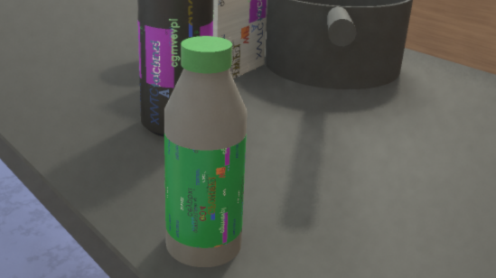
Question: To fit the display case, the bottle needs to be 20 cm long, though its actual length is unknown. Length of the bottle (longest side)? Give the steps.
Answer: Distance ≈ 36.1 cm
Edge pixels: (205, 36), (205, 266)
Size in pixels = 266 - 36 = 230 px
Focal length ≈ 590 px
Actual size = distance × size in pixels / focal length = 36.1 × 230 / 590 = 14.1 cm
